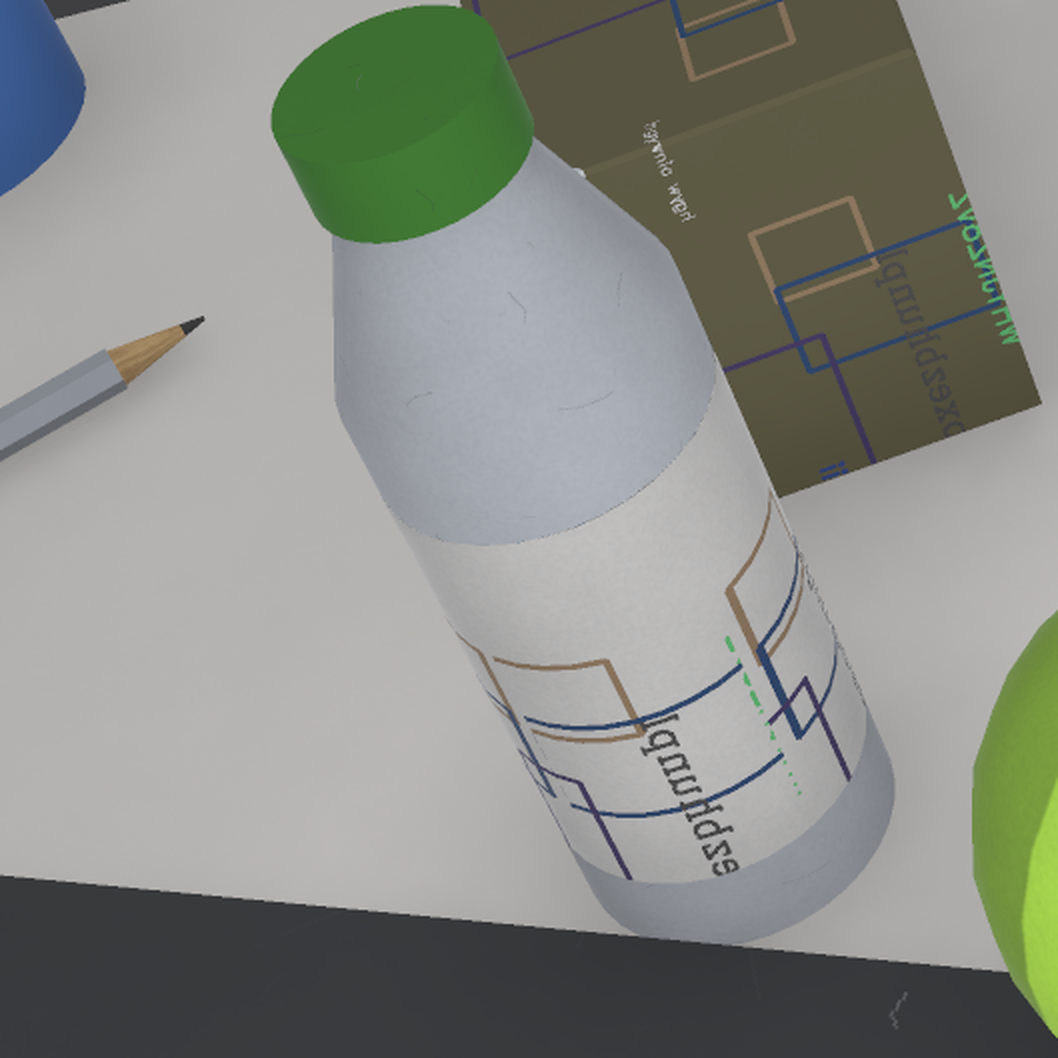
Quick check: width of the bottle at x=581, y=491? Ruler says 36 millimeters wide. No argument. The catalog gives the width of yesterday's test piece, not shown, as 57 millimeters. 36 millimeters.
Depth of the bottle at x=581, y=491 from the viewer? 349 millimeters.
